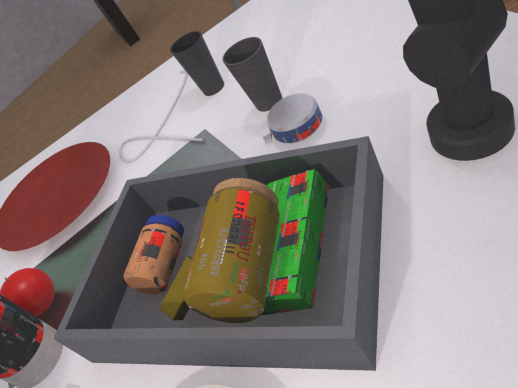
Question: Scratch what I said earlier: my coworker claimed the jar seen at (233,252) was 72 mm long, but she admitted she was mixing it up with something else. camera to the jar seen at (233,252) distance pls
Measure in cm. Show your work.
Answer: Physical size ~ 15.9 cm
Endpoints: (220, 320), (244, 178)
Size in pixels = sqrt((244 - 220)**2 + (320 - 178)**2) = 144 px
Focal length ~ 490 px
Depth = focal length * physical size / size in pixels = 490 * 15.9 / 144 = 54.1 cm
